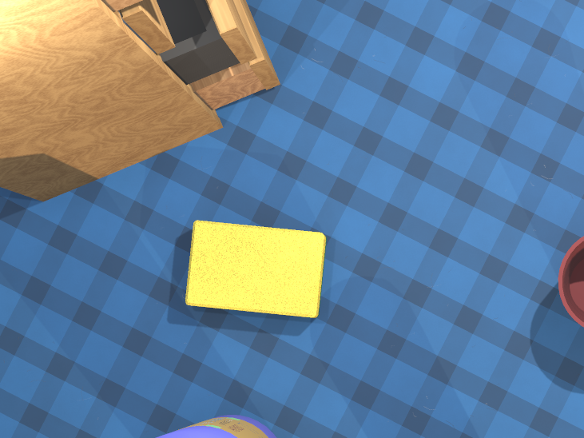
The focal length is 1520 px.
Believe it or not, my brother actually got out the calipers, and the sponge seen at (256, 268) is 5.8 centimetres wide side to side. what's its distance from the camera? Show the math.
Actual size = 5.8 cm (as stated)
Edge pixels: (251, 310), (260, 226)
Apparent size = √((260 - 251)² + (310 - 226)²) = 84 px
Depth = focal length × actual size / apparent size = 1520 × 5.8 / 84 = 105.0 cm
